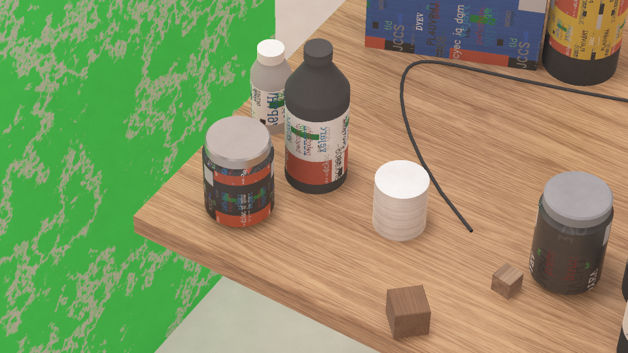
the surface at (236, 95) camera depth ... 2.52 m
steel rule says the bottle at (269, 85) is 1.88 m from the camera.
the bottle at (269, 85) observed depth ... 1.88 m
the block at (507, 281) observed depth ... 1.74 m
